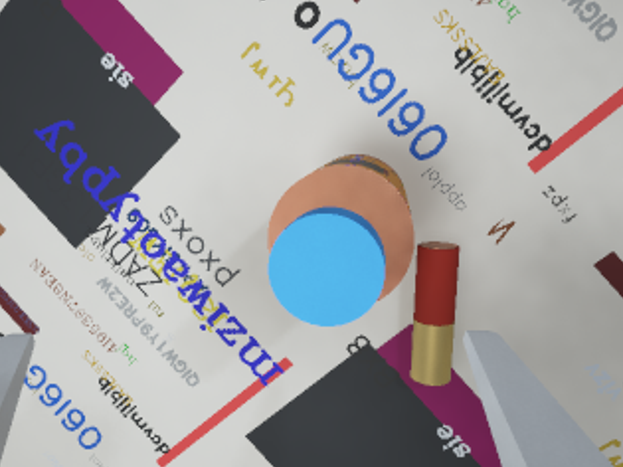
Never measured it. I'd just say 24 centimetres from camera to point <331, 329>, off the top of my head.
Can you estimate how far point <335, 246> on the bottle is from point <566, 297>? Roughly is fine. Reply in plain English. The Euclidean distance from point <335, 246> on the bottle to point <566, 297> measures 17 centimetres.
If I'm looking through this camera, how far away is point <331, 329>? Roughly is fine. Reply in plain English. Relative to the camera, point <331, 329> sits at a depth of 29 centimetres.
